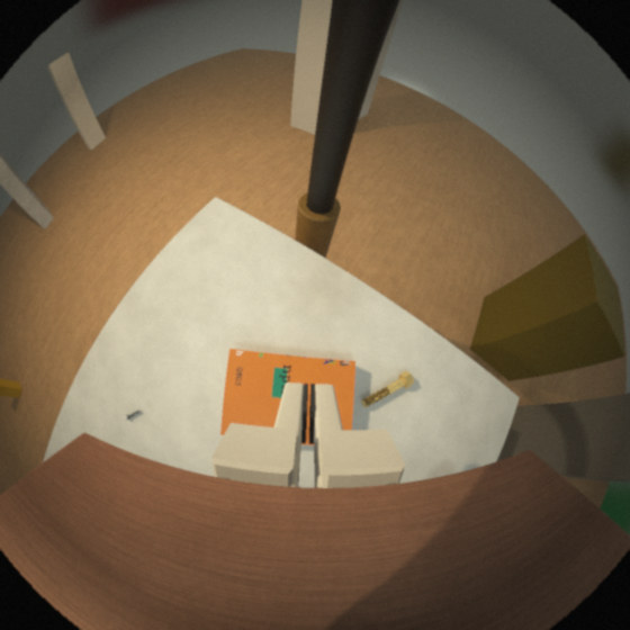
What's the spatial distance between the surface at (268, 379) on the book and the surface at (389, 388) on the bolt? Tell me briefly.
I'd say 19.3 cm.
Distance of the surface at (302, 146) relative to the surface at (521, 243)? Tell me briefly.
Approximately 197.7 cm.
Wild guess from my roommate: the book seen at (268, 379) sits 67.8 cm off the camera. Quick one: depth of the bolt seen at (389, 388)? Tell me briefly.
Roughly 37.1 cm from the viewpoint.
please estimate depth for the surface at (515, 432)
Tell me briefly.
Maybe 94.6 cm.
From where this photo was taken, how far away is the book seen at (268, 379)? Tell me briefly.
34 cm.
